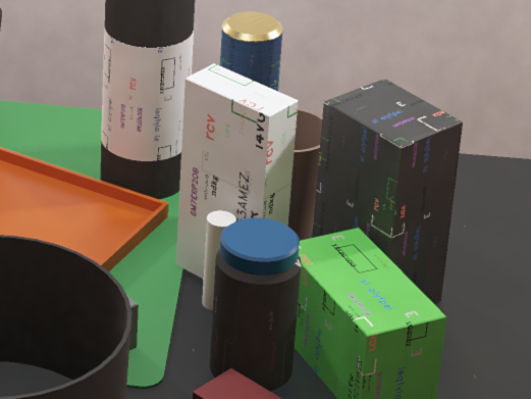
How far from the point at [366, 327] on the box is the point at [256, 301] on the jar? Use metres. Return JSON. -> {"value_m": 0.08}
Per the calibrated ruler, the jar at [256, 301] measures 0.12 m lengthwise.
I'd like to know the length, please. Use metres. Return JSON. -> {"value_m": 0.12}
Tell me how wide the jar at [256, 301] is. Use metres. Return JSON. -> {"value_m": 0.06}
